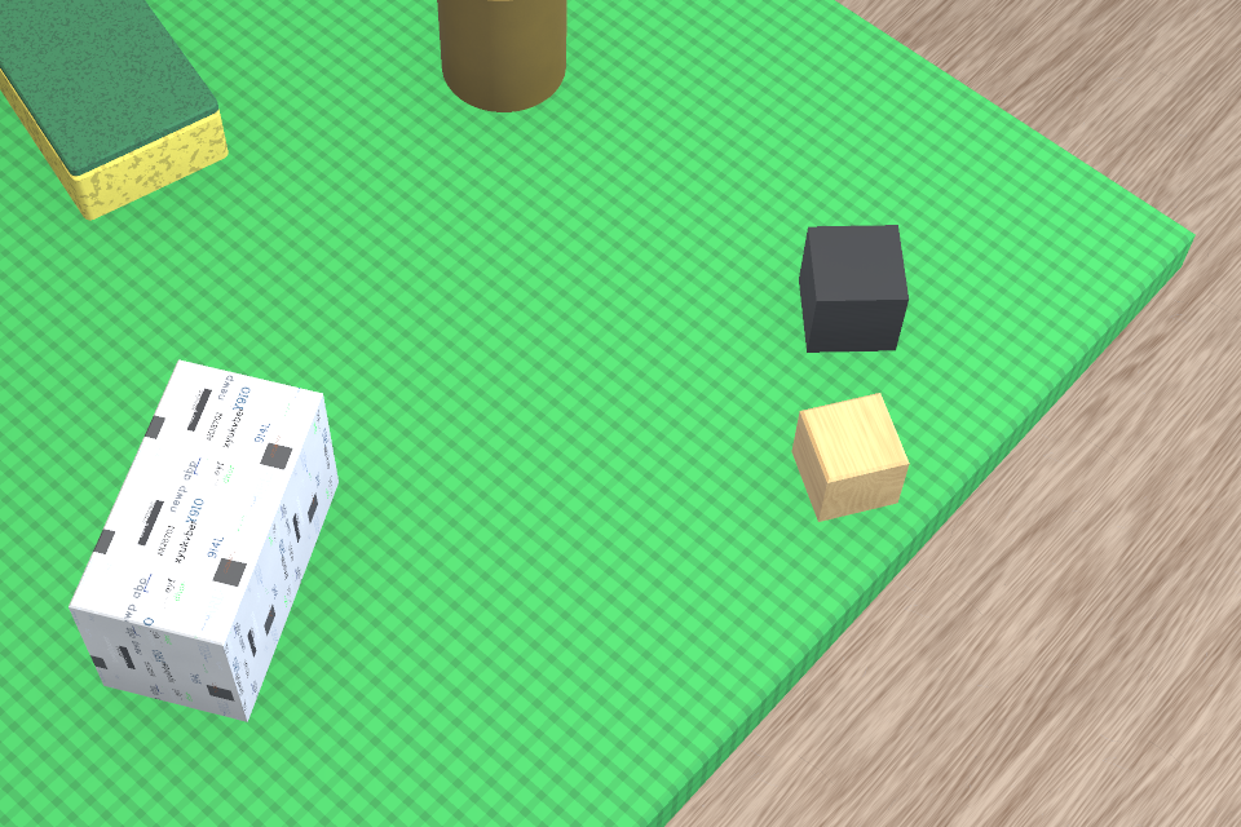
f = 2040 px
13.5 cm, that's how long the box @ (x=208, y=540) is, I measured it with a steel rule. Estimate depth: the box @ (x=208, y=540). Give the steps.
Physical span = 13.5 cm (your figure)
Opposite edges: (146, 695), (266, 380)
Span in the image = sqrt((266 - 146)^2 + (695 - 380)^2) = 337 px
Depth = focal length * physical span / span in the image = 2040 * 13.5 / 337 = 81.7 cm
